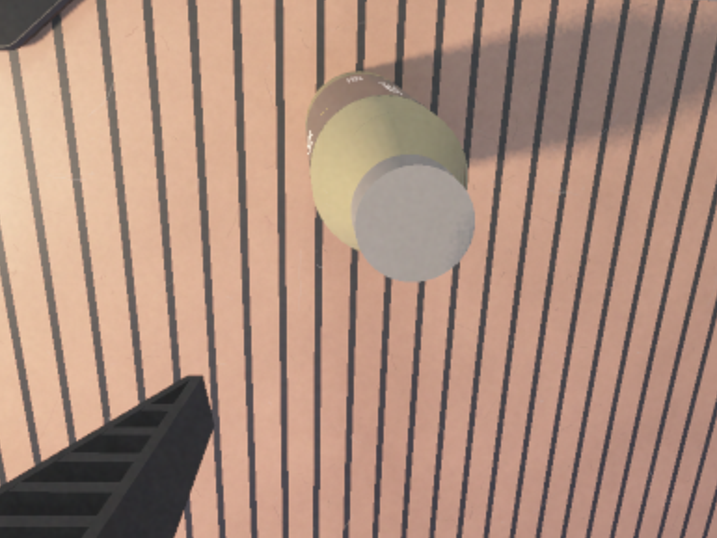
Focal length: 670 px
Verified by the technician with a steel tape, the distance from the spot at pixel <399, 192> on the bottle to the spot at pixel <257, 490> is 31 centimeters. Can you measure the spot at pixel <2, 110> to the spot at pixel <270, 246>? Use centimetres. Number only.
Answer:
14.3
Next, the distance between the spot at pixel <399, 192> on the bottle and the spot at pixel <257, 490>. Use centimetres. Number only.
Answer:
31
